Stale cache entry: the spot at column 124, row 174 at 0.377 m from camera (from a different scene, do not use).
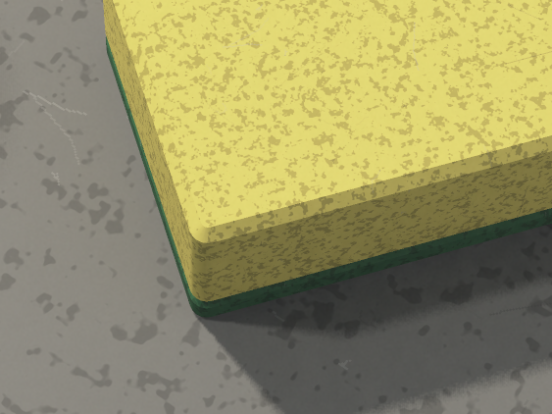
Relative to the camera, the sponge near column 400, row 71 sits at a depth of 0.382 m.
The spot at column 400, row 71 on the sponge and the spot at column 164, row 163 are 0.045 m apart.
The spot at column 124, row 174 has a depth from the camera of 0.409 m.
